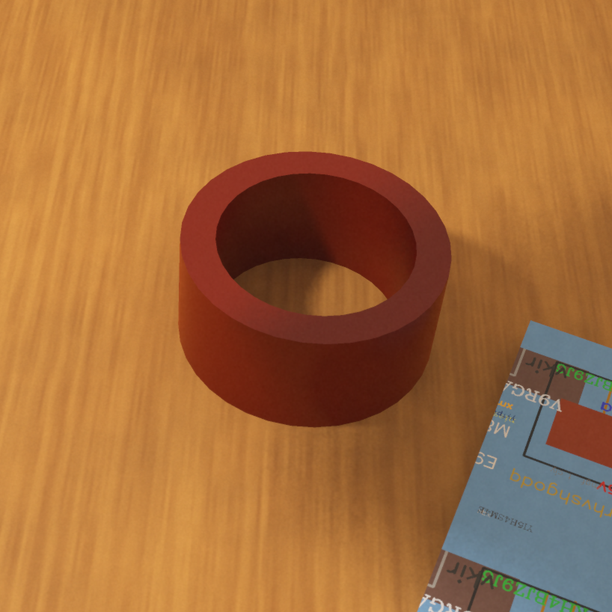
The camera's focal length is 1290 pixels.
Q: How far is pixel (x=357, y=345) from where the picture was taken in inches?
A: ~17.9 inches
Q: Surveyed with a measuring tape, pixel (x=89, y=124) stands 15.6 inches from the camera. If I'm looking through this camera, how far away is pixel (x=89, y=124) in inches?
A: 15.6 inches
